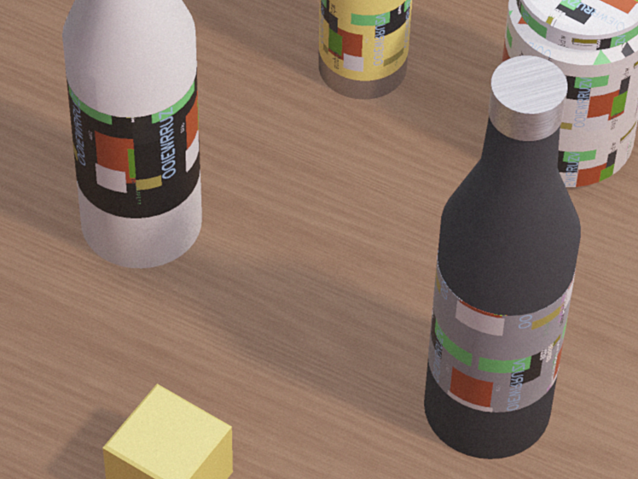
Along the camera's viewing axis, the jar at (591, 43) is 114.6 cm out.
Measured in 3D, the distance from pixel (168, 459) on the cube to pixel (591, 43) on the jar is 27.7 cm.
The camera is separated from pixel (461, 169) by 124.2 cm.
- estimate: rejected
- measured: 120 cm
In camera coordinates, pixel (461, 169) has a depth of 120 cm.
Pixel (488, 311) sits 101.1 cm from the camera.
